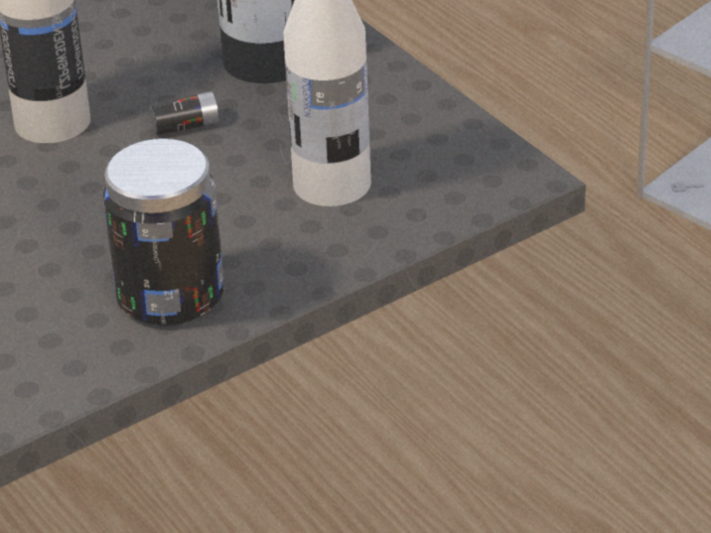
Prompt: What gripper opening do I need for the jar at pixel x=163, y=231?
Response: Roughly 0.08 metres

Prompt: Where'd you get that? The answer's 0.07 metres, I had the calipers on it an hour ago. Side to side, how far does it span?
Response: 0.07 metres

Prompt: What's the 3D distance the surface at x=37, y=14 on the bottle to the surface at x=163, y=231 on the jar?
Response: Roughly 0.24 metres

